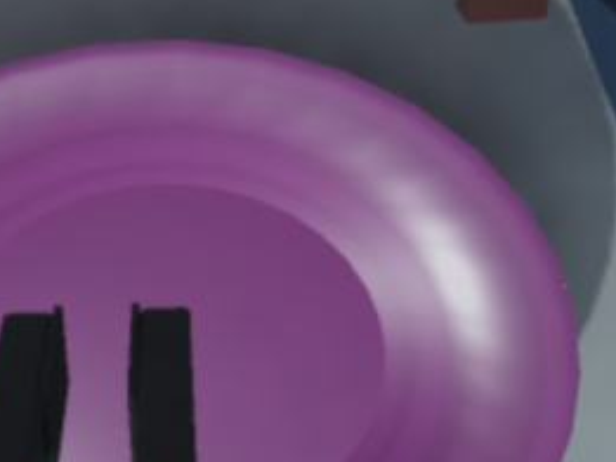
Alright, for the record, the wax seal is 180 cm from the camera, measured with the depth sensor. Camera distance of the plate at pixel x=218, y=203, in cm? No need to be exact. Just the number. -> 23
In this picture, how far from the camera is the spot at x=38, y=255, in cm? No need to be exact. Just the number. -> 23
